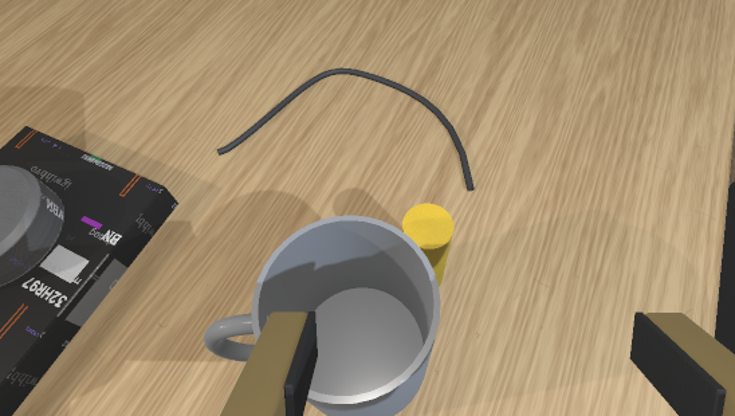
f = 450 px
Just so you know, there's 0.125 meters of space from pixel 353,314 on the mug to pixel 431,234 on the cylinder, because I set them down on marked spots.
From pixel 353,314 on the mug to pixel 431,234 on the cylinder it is 0.125 meters.
